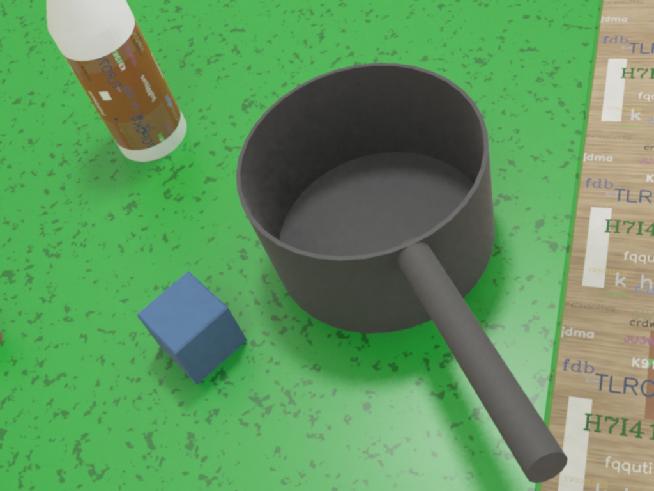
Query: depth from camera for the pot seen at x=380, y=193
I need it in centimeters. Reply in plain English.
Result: About 69.2 cm.
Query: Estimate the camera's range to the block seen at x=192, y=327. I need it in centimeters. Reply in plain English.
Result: Looks like 60.5 cm.
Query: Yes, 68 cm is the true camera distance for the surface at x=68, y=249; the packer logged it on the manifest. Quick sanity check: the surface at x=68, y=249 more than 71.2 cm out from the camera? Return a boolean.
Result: False
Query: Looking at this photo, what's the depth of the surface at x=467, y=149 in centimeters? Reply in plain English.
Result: The camera is 60.3 cm from the surface at x=467, y=149.
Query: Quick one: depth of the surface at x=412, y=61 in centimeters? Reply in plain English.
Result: The camera is 71.5 cm from the surface at x=412, y=61.
